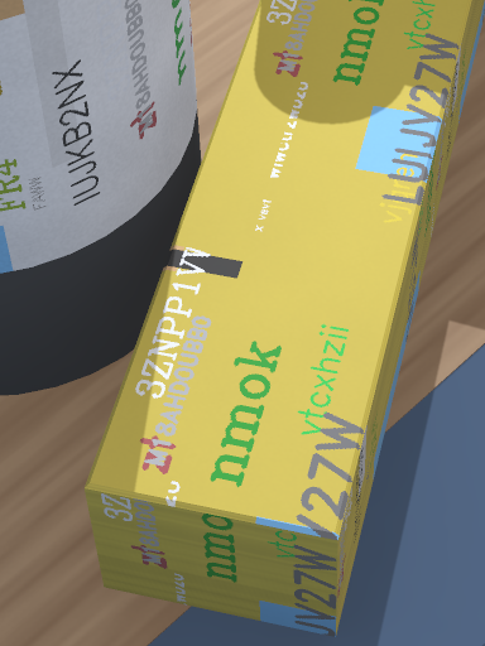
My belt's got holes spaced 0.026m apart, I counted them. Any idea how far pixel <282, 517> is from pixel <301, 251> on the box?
About 0.058m.

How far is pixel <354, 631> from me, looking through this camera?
About 0.321m.

